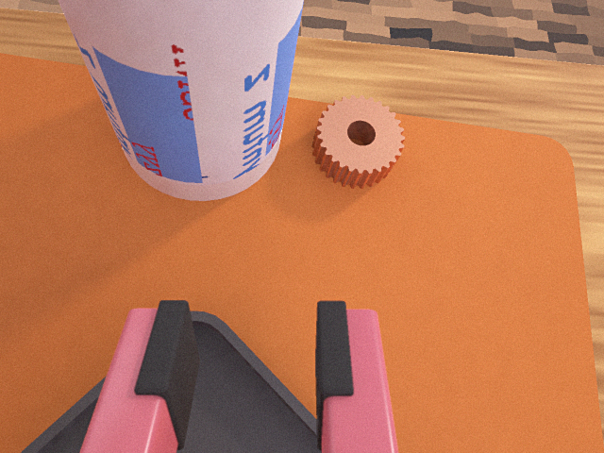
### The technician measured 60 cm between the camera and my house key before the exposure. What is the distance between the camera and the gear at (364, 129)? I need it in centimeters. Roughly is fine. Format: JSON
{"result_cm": 21}

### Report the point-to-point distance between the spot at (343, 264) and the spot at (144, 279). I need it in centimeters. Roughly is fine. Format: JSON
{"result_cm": 8}

